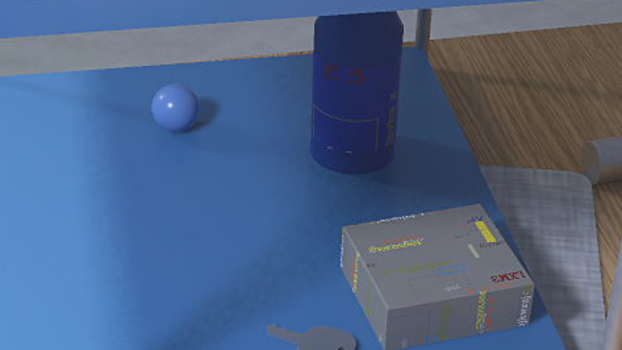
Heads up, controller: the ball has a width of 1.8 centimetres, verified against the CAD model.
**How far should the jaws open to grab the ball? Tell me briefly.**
1.8 centimetres

